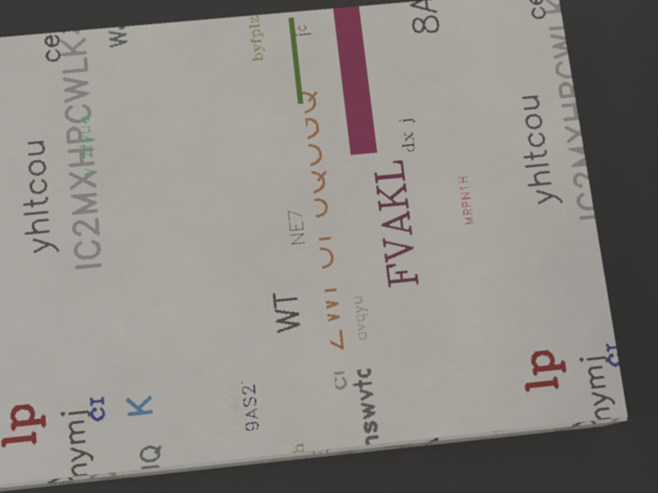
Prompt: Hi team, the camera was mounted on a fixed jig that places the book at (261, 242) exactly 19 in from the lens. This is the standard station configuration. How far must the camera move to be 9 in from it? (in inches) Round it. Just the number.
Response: 10

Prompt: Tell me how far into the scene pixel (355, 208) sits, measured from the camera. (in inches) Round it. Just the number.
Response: 19

